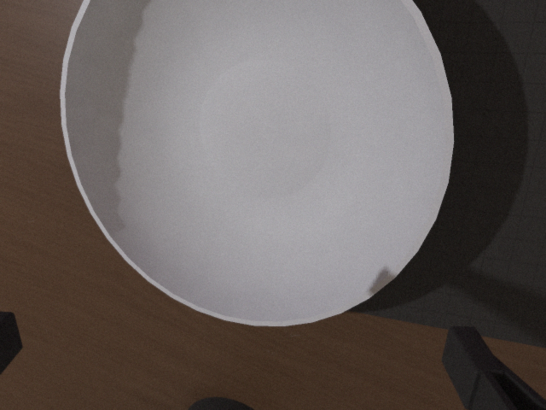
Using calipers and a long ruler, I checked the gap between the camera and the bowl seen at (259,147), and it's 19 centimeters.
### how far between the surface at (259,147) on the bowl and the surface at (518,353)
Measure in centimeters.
15.2

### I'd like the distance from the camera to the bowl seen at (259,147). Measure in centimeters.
19

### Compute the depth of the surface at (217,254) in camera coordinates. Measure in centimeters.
20.1

